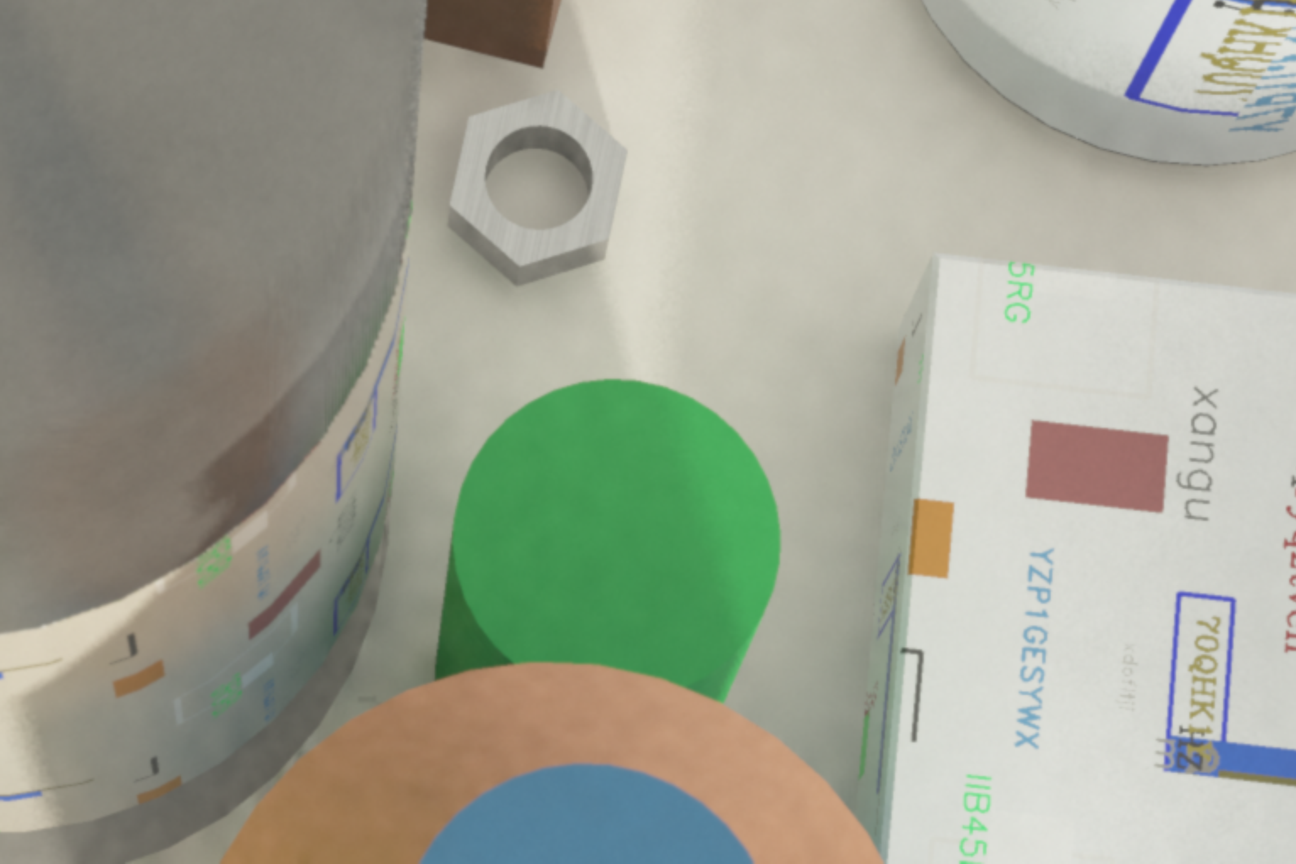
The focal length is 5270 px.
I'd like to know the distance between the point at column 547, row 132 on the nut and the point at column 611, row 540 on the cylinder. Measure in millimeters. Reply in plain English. Between the point at column 547, row 132 on the nut and the point at column 611, row 540 on the cylinder, the distance is 101 mm.
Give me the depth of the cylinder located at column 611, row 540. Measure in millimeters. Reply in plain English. The cylinder located at column 611, row 540 has a depth from the camera of 536 mm.
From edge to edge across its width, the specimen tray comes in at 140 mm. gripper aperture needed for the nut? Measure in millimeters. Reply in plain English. The width of the nut is 19 mm.
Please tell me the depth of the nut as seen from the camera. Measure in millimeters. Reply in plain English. In camera coordinates, the nut has a depth of 628 mm.
